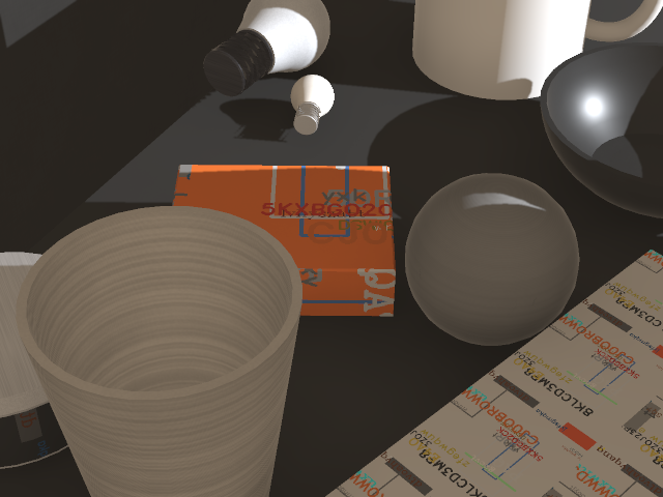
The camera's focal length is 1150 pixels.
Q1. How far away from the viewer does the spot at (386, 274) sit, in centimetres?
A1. 45.4 centimetres.

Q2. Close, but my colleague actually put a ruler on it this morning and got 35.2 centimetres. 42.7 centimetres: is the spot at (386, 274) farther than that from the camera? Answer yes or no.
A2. No.

